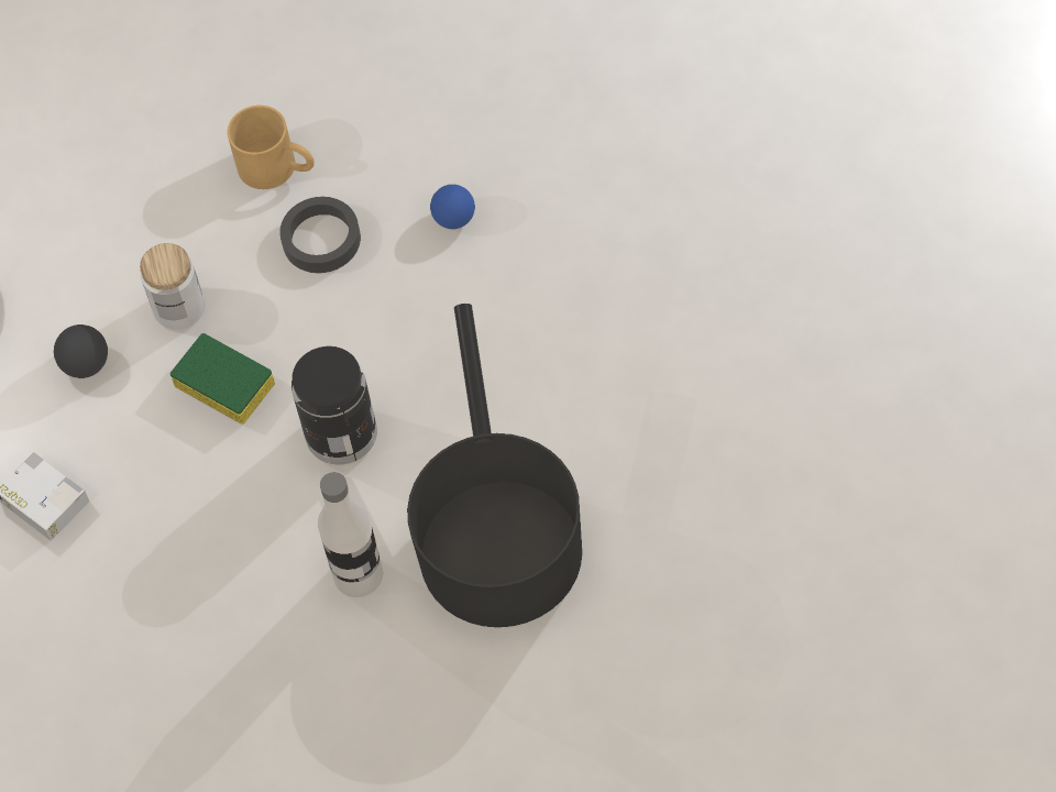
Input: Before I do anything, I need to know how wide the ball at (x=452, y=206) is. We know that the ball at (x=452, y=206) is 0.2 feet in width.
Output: 0.2 feet
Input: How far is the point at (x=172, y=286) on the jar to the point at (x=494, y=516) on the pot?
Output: 1.8 feet
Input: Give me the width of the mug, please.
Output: 0.3 feet
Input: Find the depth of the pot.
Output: 12.5 feet
